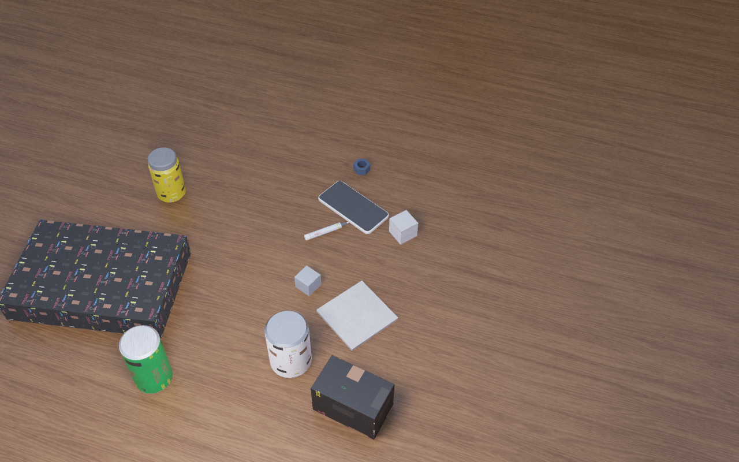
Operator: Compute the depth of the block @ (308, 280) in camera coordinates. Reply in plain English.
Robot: 4.8 ft from the camera.
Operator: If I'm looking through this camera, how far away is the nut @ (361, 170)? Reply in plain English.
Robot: Close to 5.5 ft.
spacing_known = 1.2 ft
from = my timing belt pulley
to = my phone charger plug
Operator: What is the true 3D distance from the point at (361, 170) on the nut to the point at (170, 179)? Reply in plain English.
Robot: Approximately 1.3 ft.
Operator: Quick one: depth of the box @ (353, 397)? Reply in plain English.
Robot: The depth is 4.2 ft.
